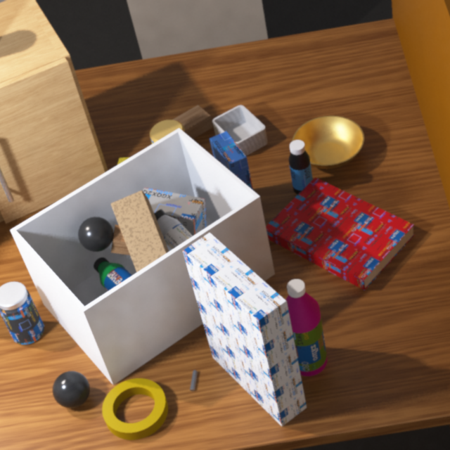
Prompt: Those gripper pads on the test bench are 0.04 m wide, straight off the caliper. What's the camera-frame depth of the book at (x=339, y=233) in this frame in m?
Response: The depth is 2.16 m.

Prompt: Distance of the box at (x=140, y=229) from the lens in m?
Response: Roughly 1.97 m.

